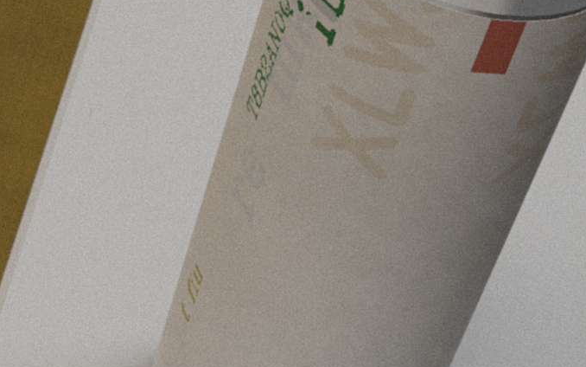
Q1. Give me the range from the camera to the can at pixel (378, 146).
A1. Depth: 327 millimeters.

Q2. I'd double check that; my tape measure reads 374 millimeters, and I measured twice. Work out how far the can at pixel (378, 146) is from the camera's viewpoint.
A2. The camera is 374 millimeters from the can at pixel (378, 146).

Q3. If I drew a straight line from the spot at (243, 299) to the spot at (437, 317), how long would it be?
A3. 38 millimeters

